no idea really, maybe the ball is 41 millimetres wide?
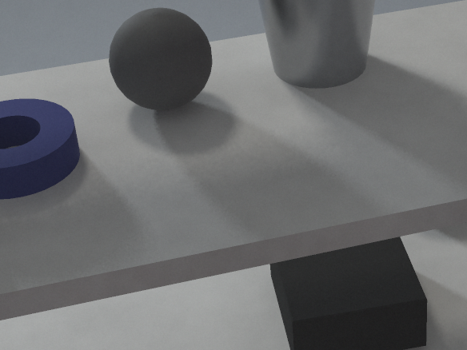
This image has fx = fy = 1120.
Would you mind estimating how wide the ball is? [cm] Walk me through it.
Distance from the camera ≈ 61.2 cm
Opposite edges: (109, 59), (211, 59)
Span in the image = 211 − 109 = 102 px
Real span = distance from the camera × span in the image ÷ focal length = 61.2 × 102 ÷ 1120 = 5.6 cm
